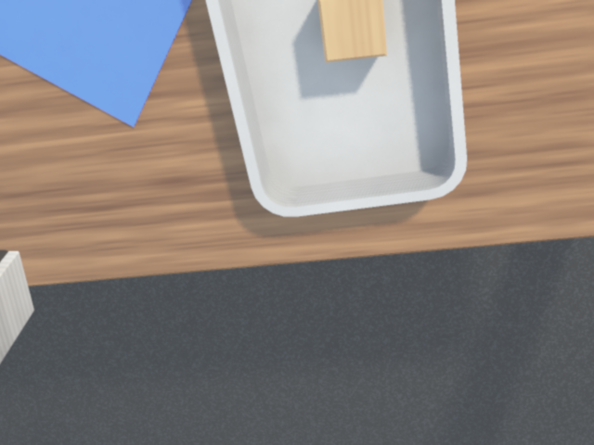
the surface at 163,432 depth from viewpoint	159.9cm
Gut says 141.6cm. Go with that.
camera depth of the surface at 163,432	159.9cm
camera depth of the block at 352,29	28.3cm
